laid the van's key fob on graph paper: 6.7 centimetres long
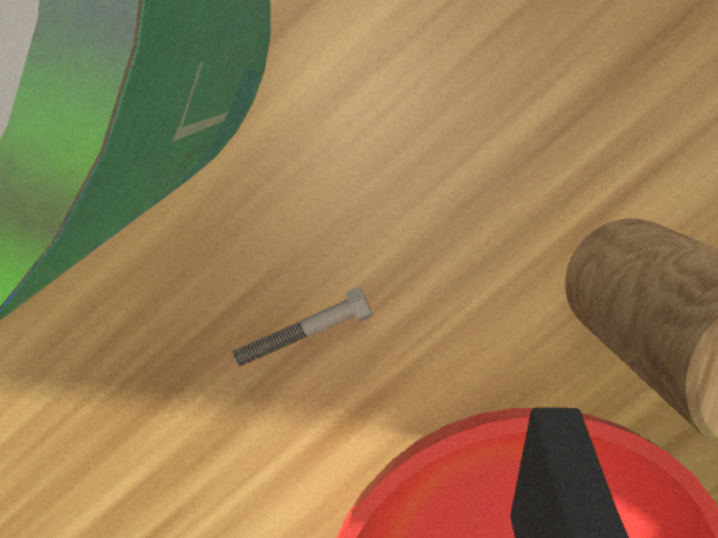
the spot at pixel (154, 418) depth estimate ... 16.1 centimetres
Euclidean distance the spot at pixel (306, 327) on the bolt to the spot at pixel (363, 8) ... 6.5 centimetres
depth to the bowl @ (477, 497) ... 16.6 centimetres
